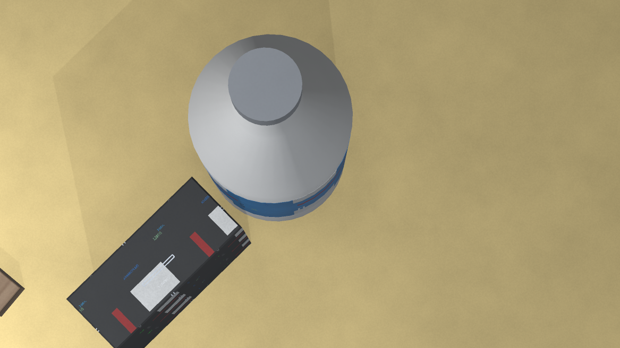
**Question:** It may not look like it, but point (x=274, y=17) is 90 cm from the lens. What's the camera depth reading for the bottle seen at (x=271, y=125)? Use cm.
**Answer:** 67.2 centimetres

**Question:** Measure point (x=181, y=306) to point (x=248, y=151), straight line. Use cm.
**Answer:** 16.1 centimetres

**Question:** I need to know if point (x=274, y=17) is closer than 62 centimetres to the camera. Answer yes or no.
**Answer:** no

